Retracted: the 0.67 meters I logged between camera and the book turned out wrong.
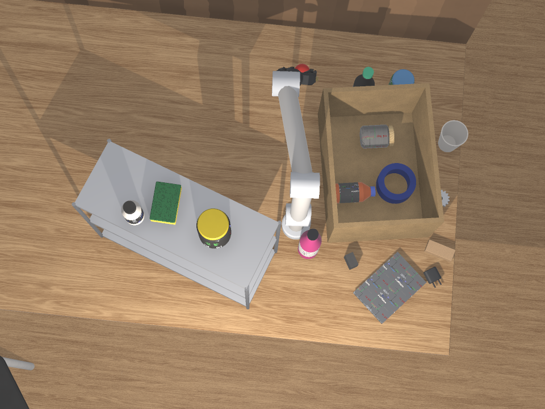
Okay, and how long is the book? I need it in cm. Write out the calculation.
Depth ≈ 254.3 cm
Edges: (367, 308), (411, 267)
Apparent size = √((411 − 367)² + (308 − 267)²) = 60 px
Focal length ≈ 880 px
Physical size = depth × apparent size ÷ focal length = 254.3 × 60 ÷ 880 = 17.3 cm
